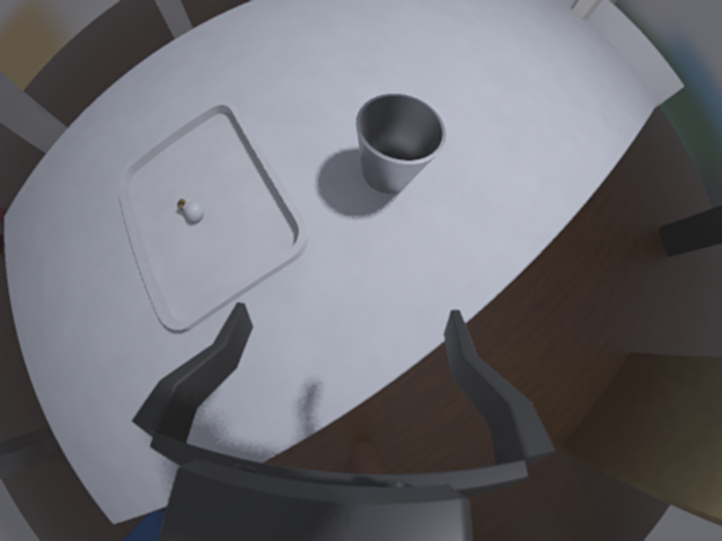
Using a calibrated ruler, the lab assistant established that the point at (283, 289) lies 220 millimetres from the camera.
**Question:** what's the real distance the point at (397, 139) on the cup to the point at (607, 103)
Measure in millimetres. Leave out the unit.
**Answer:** 449

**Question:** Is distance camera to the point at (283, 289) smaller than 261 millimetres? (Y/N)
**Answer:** Y

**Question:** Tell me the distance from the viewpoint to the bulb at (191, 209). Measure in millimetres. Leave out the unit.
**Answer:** 205

